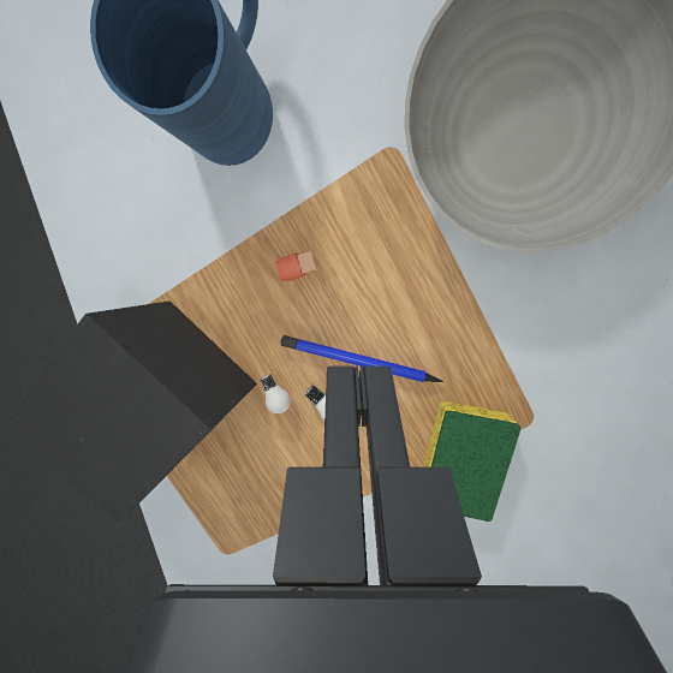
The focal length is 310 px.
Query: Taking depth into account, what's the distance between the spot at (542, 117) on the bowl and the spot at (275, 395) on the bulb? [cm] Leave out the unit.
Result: 29.3
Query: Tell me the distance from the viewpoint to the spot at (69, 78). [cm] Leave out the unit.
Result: 25.6
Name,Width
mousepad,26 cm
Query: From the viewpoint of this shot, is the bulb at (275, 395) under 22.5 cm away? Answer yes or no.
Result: No.
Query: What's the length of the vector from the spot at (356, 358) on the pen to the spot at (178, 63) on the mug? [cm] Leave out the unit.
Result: 25.5
